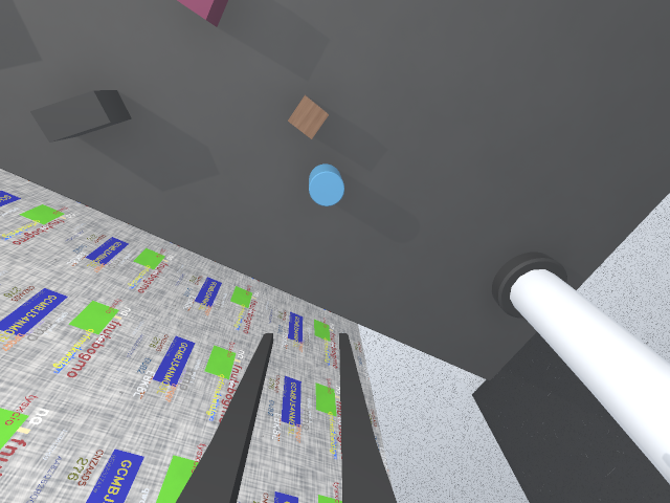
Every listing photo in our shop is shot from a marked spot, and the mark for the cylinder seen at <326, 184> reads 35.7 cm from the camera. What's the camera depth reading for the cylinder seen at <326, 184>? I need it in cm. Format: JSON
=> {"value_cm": 35.7}
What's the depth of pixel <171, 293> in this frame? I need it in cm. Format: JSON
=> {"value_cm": 78.5}
